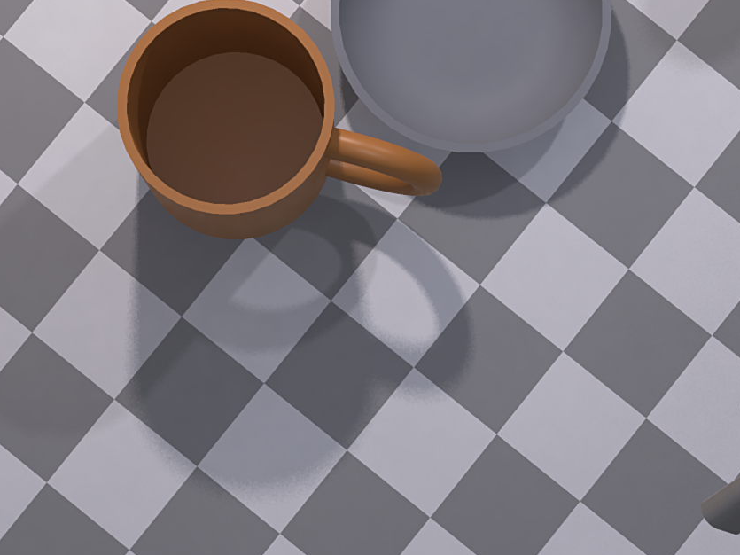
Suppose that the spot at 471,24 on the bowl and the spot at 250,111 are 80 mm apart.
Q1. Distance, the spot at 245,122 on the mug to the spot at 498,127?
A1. 85 mm

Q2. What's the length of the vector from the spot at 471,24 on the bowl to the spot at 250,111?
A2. 80 mm

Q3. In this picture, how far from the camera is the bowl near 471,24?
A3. 730 mm

